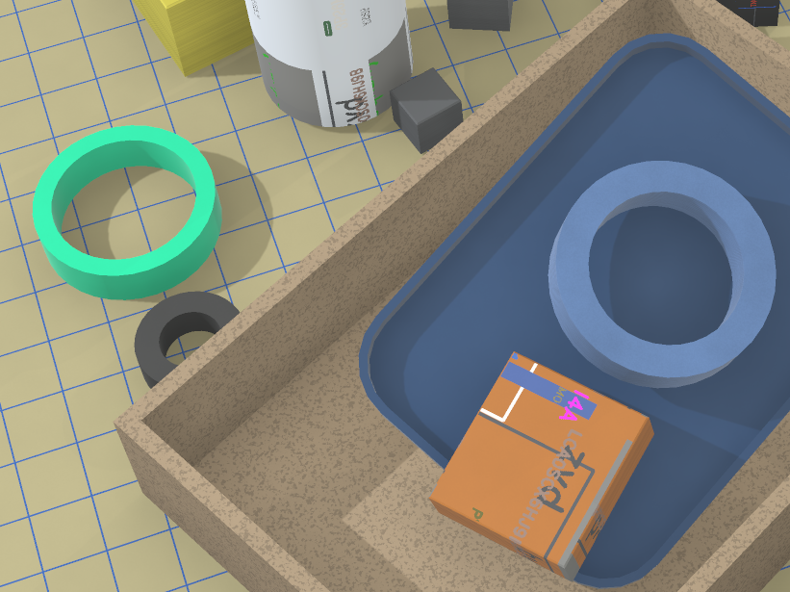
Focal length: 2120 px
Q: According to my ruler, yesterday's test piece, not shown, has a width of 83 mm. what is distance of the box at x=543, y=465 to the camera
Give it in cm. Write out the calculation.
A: Actual size ≈ 7.7 cm
Edge pixels: (471, 424), (614, 504)
Size in pixels = √((614 - 471)² + (504 - 424)²) = 164 px
Depth = focal length × actual size / size in pixels = 2120 × 7.7 / 164 = 99.5 cm
